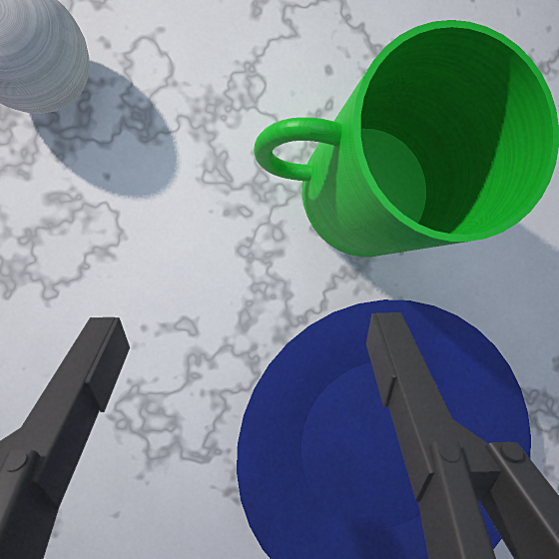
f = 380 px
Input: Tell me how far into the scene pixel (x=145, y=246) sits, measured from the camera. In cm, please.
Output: about 24.5 cm
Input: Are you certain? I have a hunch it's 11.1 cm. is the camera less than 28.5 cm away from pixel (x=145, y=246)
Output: yep
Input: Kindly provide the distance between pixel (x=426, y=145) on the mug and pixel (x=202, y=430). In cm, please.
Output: about 23.9 cm
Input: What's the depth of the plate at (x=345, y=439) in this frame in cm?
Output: about 25.8 cm
